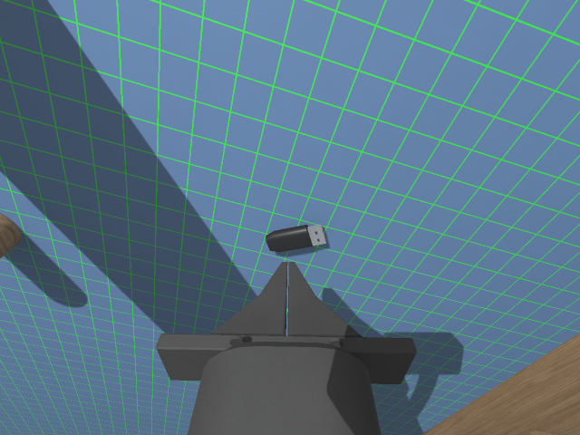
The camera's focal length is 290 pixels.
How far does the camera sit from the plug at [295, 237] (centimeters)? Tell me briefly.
It's about 18.5 centimetres away.
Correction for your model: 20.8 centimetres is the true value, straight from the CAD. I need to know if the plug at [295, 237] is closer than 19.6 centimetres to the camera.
no
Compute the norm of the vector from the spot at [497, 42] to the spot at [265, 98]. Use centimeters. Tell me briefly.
I get 11.7 centimetres.
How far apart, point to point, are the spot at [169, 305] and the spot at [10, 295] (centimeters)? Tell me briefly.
I get 15.3 centimetres.
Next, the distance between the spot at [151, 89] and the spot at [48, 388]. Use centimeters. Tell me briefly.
It comes to 45.7 centimetres.
